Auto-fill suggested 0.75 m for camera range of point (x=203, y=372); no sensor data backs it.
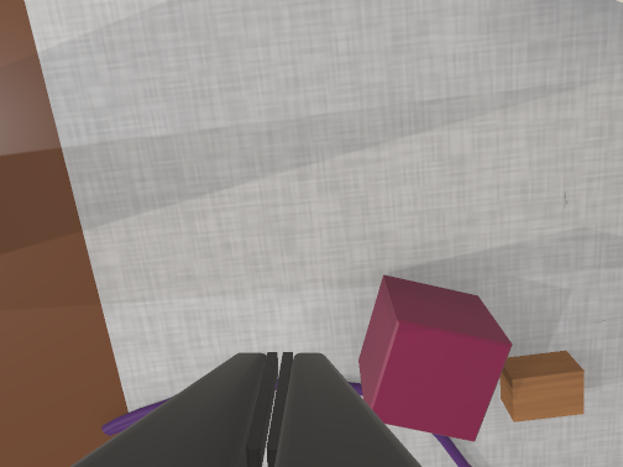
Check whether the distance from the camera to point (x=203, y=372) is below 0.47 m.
yep
